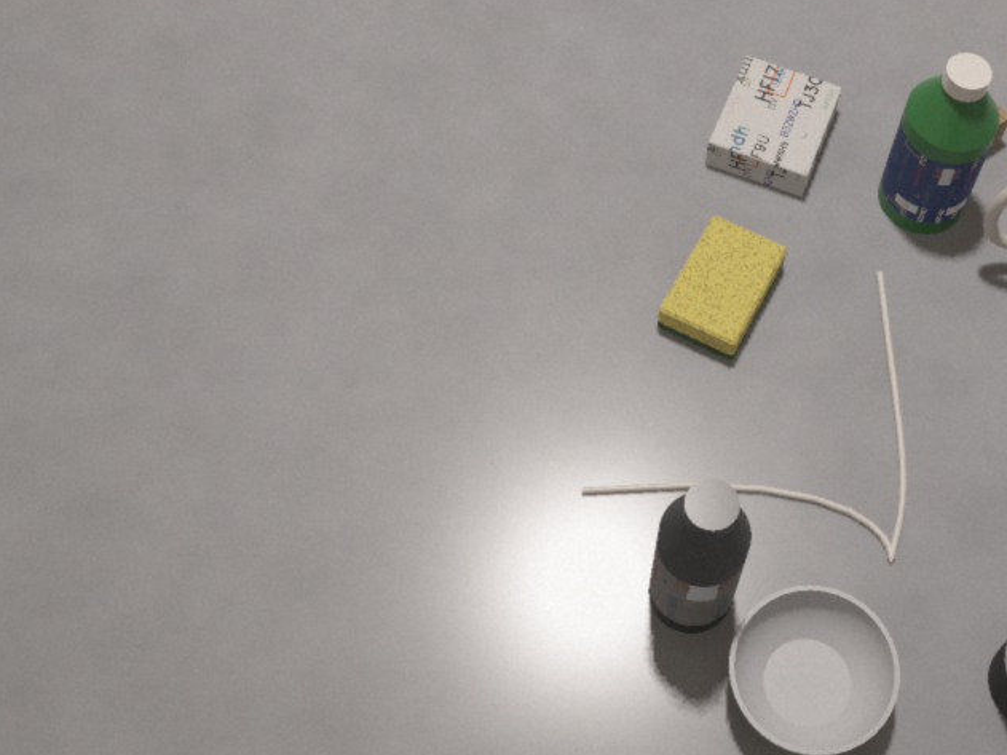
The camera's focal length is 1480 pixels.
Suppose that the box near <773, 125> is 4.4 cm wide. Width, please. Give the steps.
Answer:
True span = 4.4 cm (your figure)
No estimate is needed, so the answer is 4.4 cm.
